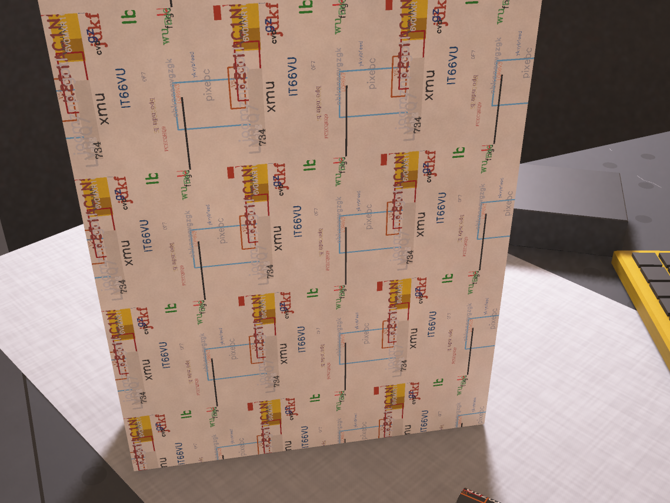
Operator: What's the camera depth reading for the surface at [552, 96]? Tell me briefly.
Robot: Estimated at 111.7 centimetres.
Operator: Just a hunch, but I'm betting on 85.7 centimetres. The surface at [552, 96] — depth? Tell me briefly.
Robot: 111.7 centimetres or so.
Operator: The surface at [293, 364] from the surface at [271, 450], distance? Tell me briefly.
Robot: Just about 5.9 centimetres.
